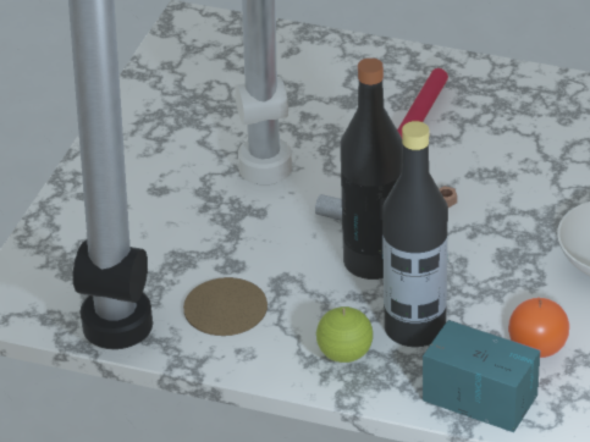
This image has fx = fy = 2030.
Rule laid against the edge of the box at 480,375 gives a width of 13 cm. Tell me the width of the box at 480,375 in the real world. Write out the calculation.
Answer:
Actual size = 13.0 cm (your figure)
Answer: 13.0 cm
